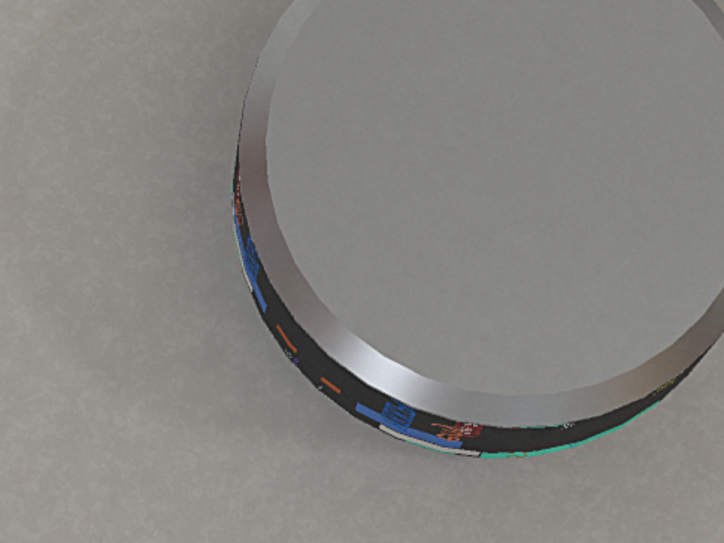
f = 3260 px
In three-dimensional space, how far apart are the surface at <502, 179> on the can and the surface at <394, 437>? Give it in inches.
roughly 1.9 in
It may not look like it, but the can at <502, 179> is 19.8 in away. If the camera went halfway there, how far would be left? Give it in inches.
9.9 in
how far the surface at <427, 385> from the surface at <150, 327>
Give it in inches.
roughly 2.2 in
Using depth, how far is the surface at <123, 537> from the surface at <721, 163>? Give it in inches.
roughly 4.4 in
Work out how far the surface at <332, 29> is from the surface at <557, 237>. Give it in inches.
roughly 1.9 in
